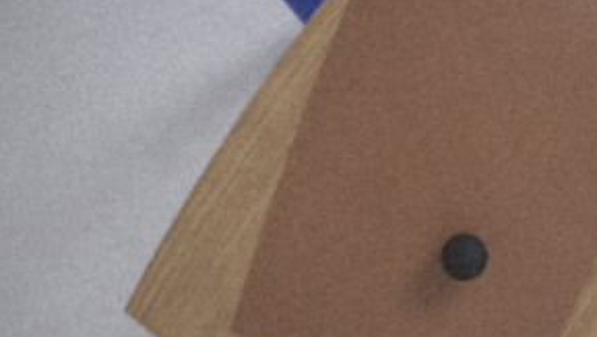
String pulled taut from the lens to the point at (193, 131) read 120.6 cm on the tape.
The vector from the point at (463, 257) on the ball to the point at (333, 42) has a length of 18.7 cm.
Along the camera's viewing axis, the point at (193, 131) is 120.6 cm out.
